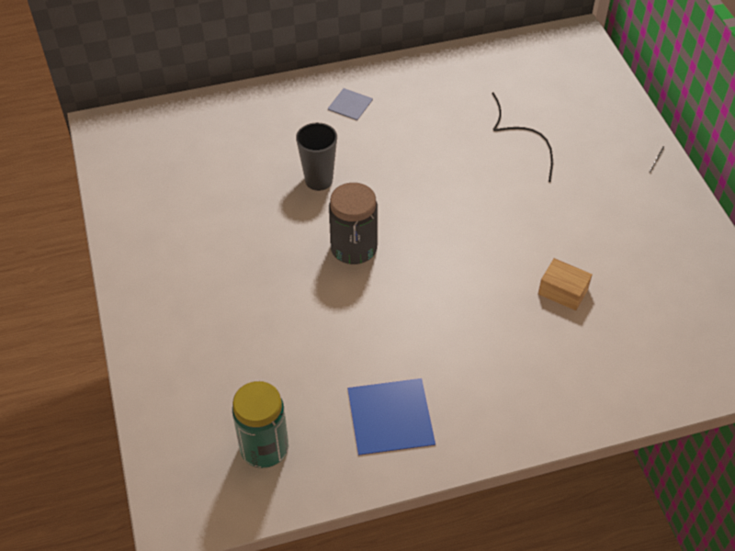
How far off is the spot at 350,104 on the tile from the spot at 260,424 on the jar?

0.73 metres

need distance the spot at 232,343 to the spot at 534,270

0.48 metres

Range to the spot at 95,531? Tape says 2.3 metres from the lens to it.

2.3 metres

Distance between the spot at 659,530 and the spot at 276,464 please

1.21 metres

